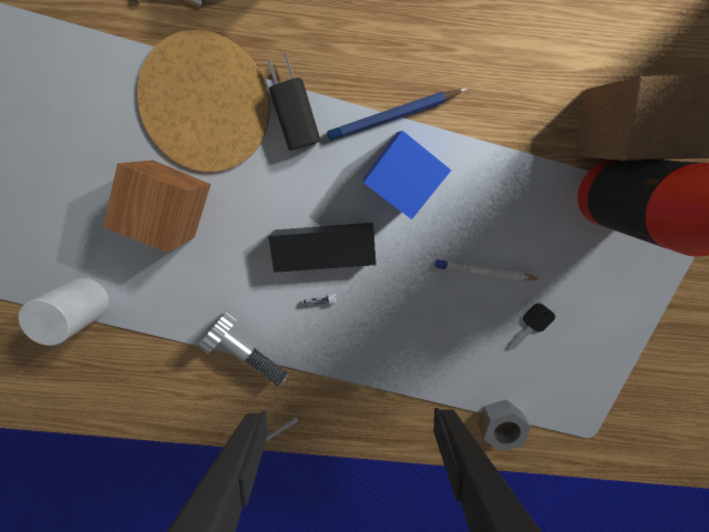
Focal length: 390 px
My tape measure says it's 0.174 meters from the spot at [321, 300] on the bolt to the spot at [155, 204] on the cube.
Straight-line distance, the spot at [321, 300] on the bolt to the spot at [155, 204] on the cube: 0.174 meters.
